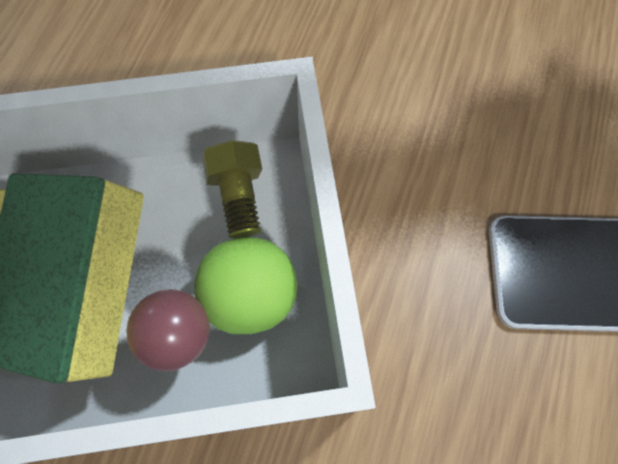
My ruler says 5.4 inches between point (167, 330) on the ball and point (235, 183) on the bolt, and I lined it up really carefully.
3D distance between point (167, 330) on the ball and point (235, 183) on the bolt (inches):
5.4
